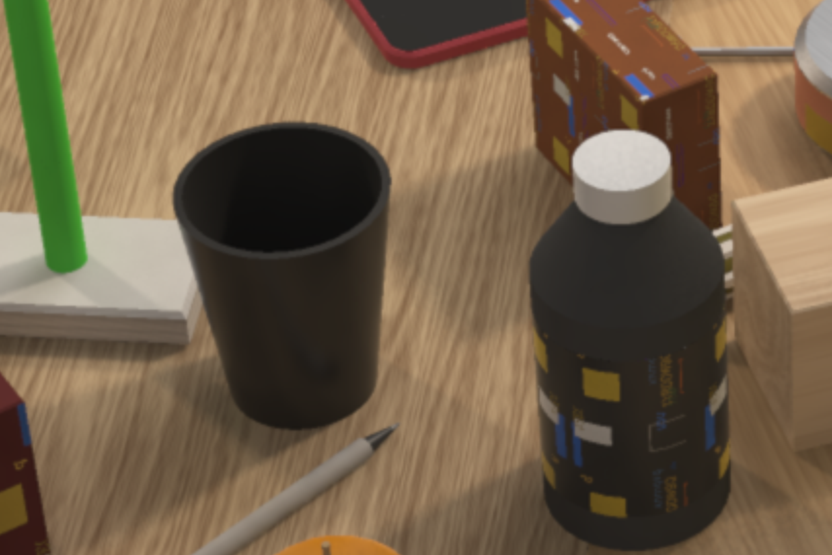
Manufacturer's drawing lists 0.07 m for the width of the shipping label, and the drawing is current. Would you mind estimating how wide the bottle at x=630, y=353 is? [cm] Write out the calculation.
Distance ~ 124.0 cm
Endpoints: (534, 345), (725, 336)
Apparent size = sqrt((725 - 534)**2 + (345 - 336)**2) = 191 px
Focal length ~ 3970 px
Real size = distance * apparent size / focal length = 124.0 * 191 / 3970 = 6.0 cm
